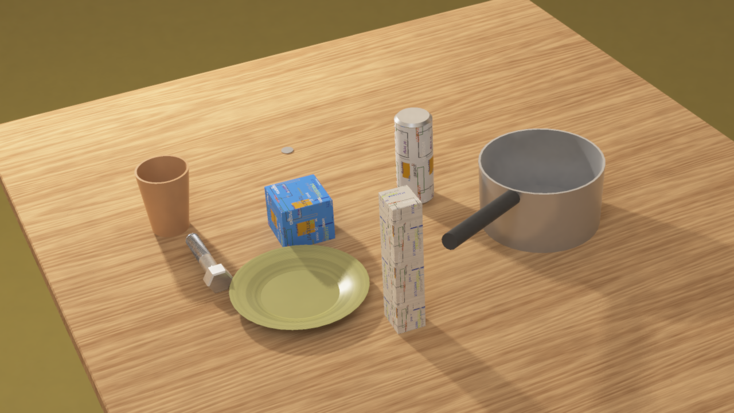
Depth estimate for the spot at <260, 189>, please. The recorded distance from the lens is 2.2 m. The camera is 2.2 m from the spot at <260, 189>.
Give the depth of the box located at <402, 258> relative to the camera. 1.79 m.
